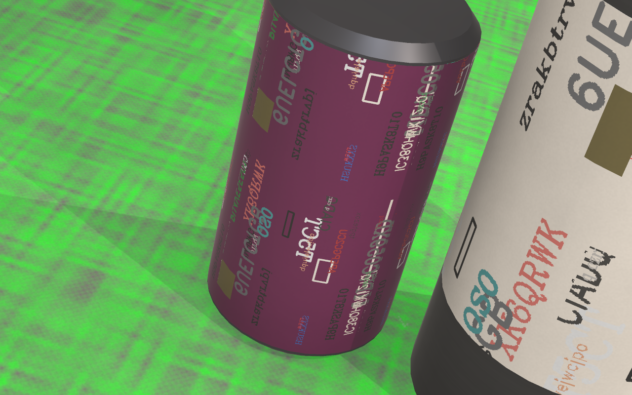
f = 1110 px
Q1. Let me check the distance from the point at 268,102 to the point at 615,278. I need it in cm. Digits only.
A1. 11.1

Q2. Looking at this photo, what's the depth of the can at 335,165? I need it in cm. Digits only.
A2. 32.6

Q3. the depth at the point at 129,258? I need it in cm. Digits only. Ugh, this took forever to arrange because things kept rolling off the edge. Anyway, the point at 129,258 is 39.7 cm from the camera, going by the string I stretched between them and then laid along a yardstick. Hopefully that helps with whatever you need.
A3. 39.7

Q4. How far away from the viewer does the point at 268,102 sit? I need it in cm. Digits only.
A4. 32.8

